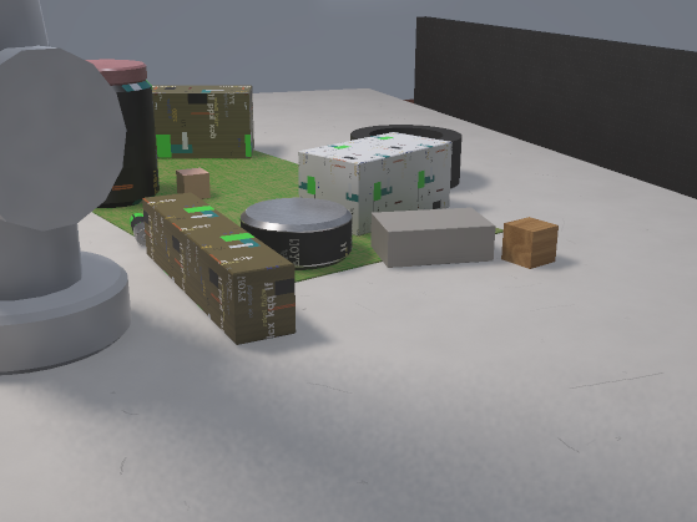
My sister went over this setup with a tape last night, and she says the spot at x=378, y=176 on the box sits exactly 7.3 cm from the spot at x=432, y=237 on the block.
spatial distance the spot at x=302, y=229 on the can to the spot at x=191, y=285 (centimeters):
7
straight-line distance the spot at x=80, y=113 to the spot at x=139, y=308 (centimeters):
10.8
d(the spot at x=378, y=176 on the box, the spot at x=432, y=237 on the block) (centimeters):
7.3
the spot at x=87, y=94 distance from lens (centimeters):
34.4
